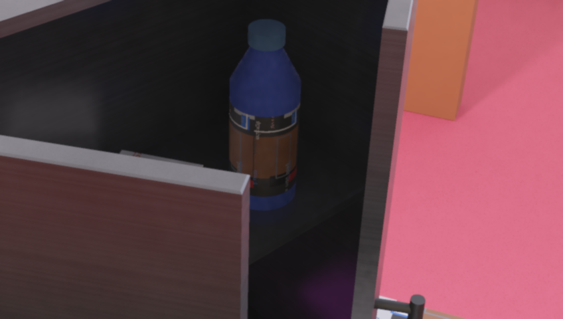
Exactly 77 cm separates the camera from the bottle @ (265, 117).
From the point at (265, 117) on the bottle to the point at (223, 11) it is 16.1 cm.
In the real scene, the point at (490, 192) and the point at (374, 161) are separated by 181.1 cm, point to point.
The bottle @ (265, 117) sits 77 cm from the camera.
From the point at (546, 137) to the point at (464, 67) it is 29.1 cm.
